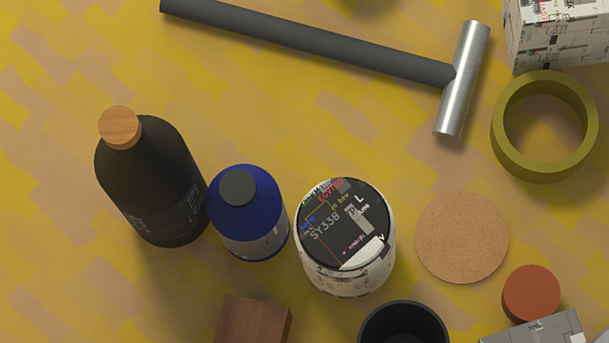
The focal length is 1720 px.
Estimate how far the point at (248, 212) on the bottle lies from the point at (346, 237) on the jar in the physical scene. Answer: 0.08 meters
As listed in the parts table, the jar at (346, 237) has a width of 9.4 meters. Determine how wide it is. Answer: That 9.4 meters doesn't fit this picture. I'd estimate 0.08 meters.
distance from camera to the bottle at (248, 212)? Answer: 1.42 meters
